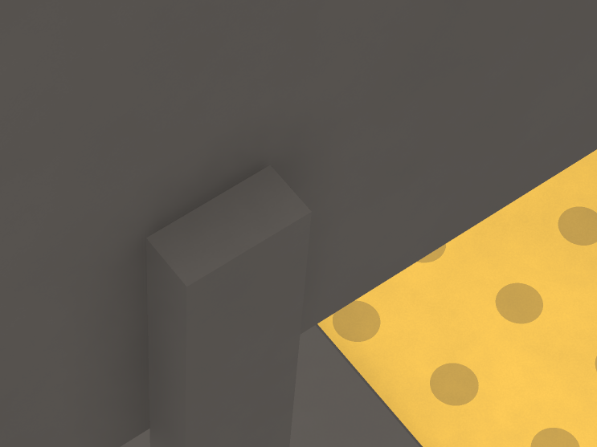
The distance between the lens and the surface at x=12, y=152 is 695 mm.
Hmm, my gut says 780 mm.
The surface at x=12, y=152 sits 695 mm from the camera.
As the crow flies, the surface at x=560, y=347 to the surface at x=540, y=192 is 92 mm.
